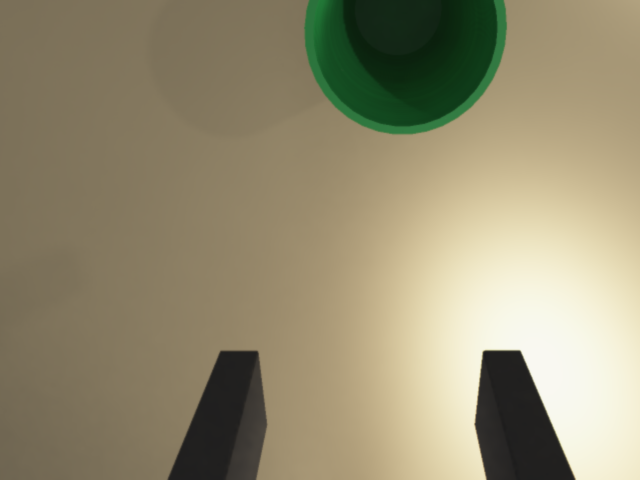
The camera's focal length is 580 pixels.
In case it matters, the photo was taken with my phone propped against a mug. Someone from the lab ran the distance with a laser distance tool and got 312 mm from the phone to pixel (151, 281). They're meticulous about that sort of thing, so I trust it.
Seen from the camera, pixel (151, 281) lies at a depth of 312 mm.
